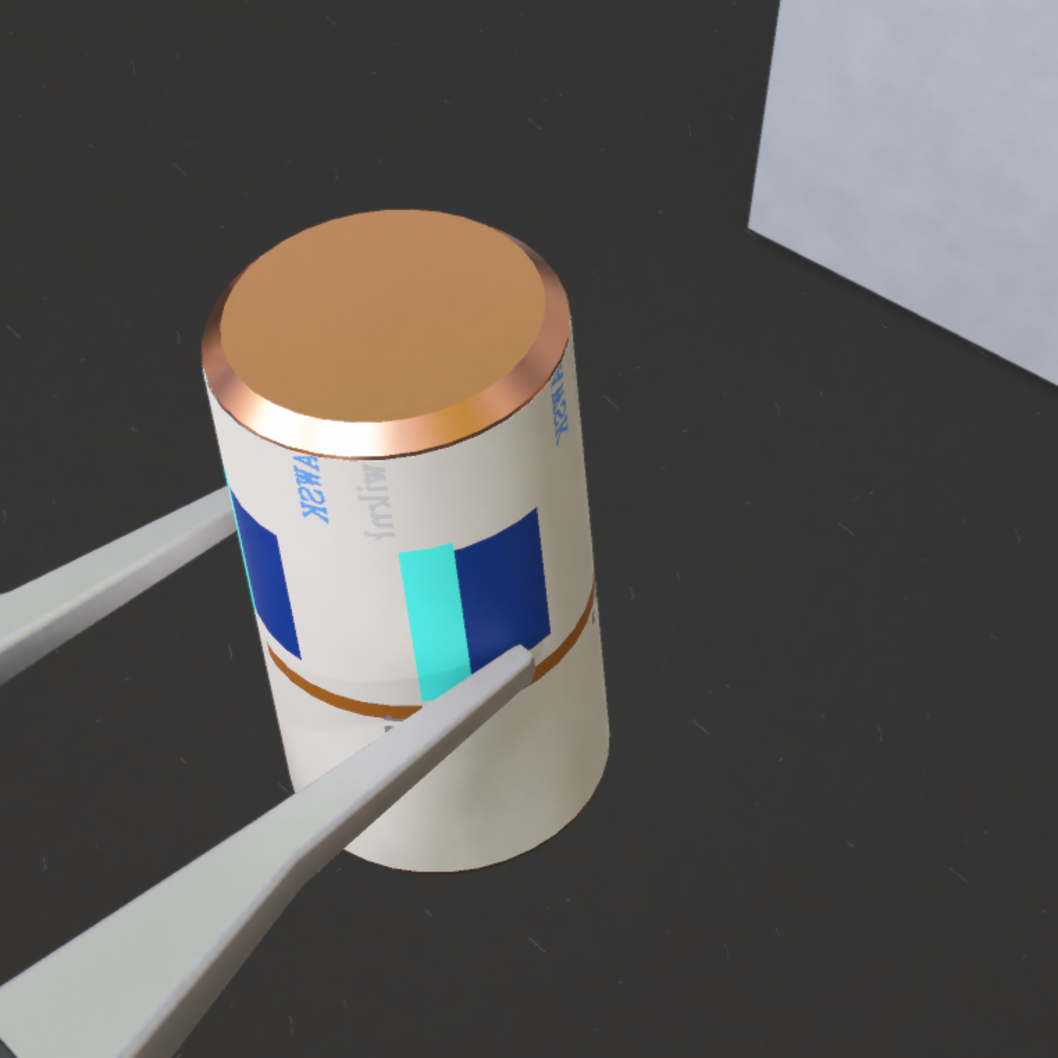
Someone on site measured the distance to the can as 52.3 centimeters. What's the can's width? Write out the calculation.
Depth ≈ 52.3 cm, as given
Edges: (248, 576), (586, 508)
Span in pixels = √((586 - 248)² + (576 - 508)²) = 345 px
Focal length ≈ 2840 px
Real span = depth × span in pixels / focal length = 52.3 × 345 / 2840 = 6.4 cm
